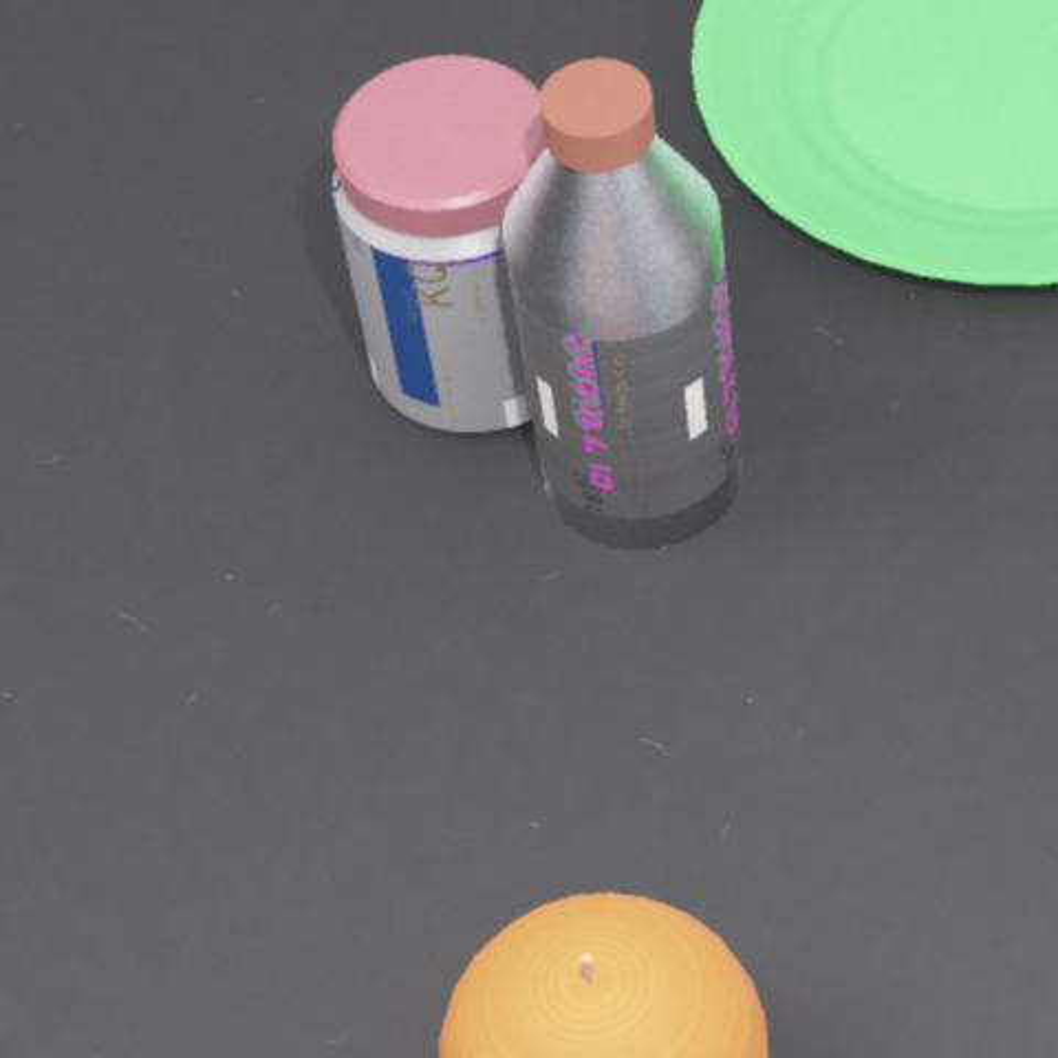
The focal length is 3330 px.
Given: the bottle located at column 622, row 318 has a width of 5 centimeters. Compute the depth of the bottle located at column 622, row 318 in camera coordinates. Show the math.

Actual span ≈ 5.0 cm (as stated)
Edge pixels: (517, 314), (726, 294)
Span in the image = √((726 − 517)² + (314 − 294)²) = 210 px
Depth = focal length × actual span ÷ span in the image = 3330 × 5.0 ÷ 210 = 79.3 cm
